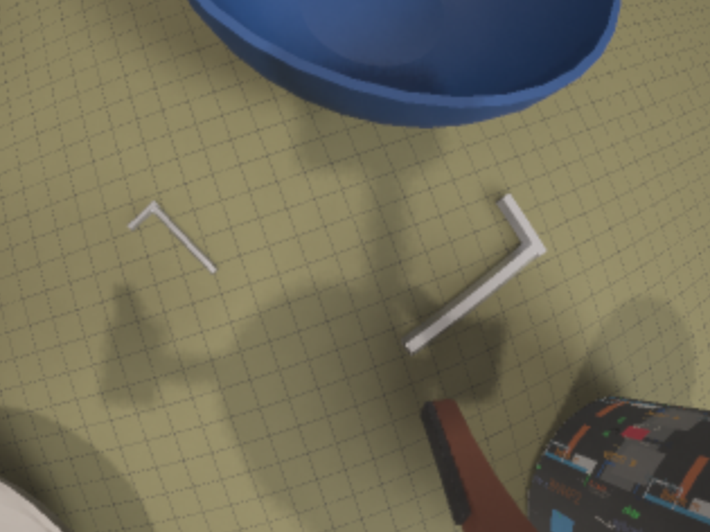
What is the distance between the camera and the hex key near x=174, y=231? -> 0.171 meters
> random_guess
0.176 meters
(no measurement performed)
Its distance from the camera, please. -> 0.171 meters
